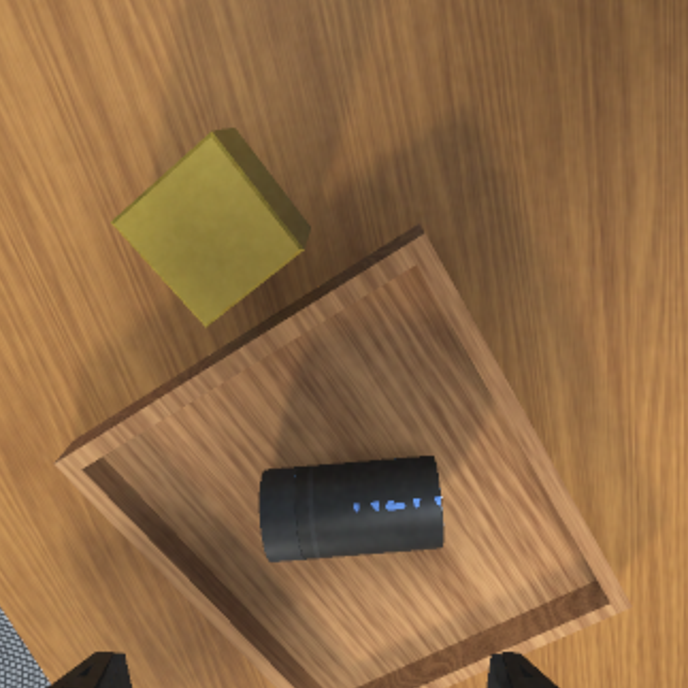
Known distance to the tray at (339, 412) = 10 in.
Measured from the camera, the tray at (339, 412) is 10 in away.
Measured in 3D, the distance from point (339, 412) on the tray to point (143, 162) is 5 in.
